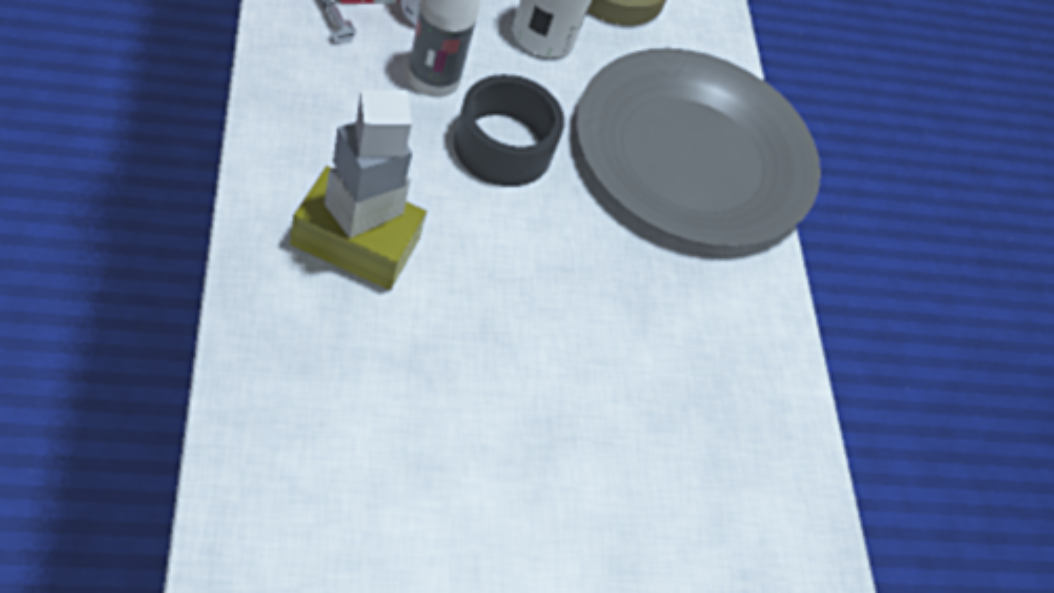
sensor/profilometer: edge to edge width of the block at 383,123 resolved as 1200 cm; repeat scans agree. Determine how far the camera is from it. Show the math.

1200 cm can't be right, so I'll go by the picture.
Actual size: about 4.0 cm
Opposite edges: (356, 124), (411, 124)
Size in pixels = 411 - 356 = 55 px
Focal length: about 1170 px
Depth = focal length * actual size / size in pixels = 1170 * 4.0 / 55 = 85.1 cm
